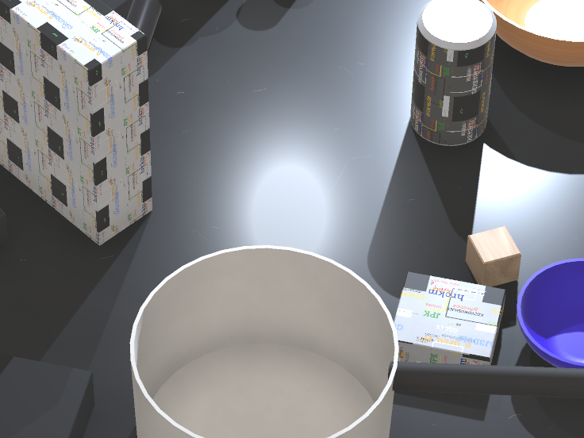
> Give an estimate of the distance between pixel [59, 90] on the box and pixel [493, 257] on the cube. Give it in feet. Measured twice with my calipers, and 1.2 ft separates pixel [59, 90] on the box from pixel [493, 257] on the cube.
1.2
